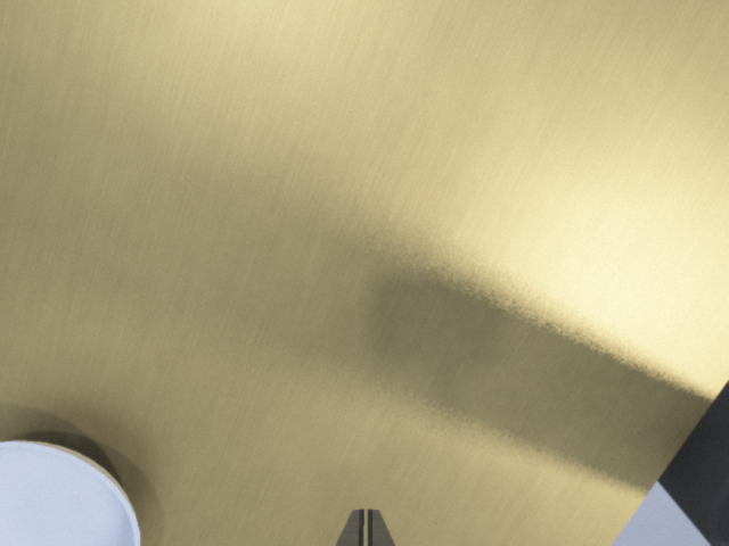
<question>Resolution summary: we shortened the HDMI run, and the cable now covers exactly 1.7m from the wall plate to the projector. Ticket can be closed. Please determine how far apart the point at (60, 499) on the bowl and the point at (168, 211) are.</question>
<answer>Approx. 0.171m</answer>
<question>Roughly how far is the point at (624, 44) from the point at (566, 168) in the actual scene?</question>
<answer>Approx. 0.054m</answer>
